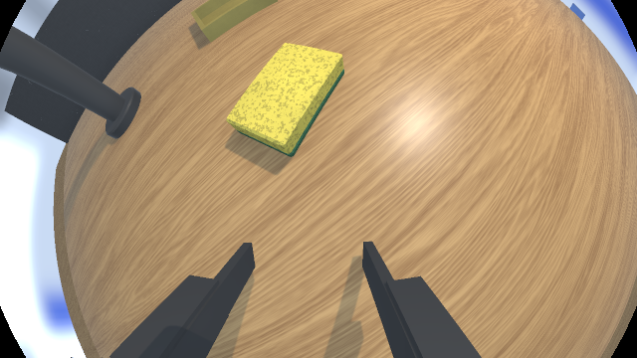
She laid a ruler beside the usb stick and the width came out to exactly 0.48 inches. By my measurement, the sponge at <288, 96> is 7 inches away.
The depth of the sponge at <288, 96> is 7 inches.
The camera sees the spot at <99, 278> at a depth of 8 inches.
